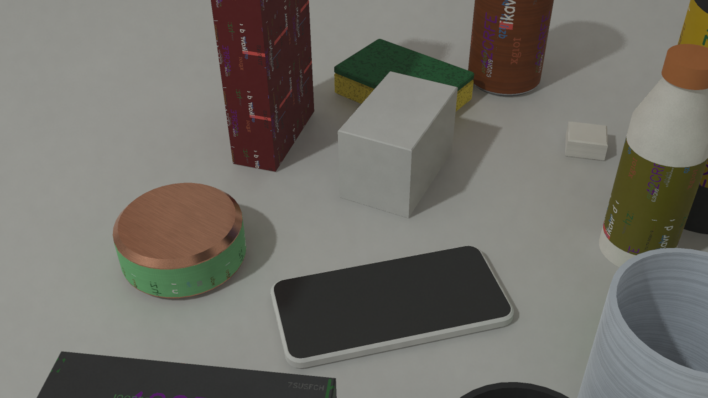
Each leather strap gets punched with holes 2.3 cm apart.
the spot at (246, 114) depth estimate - 57.7 cm
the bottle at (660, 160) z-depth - 46.1 cm
